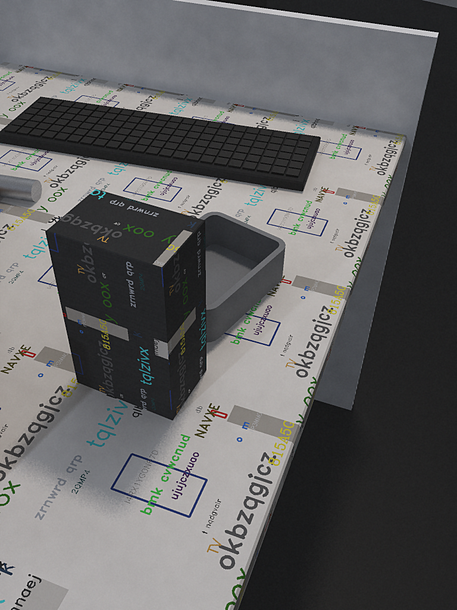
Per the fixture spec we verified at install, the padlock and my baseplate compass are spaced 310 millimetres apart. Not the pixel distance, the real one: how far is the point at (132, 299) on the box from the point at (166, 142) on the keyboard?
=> 465 millimetres
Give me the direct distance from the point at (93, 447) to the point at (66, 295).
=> 126 millimetres
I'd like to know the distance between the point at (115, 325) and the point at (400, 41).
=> 606 millimetres
